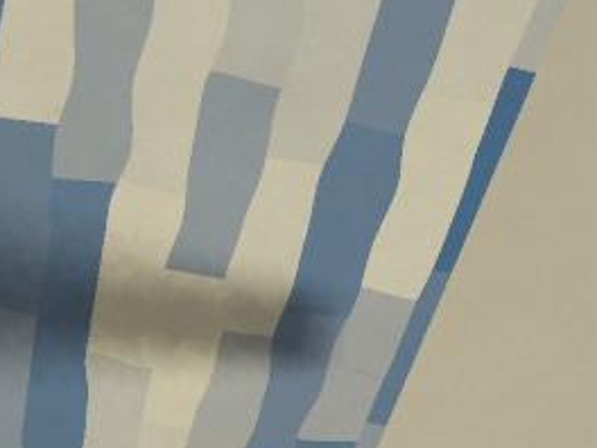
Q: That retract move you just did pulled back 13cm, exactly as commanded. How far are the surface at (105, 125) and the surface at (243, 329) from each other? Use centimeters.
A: 4.8cm
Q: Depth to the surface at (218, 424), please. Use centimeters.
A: 18.3cm
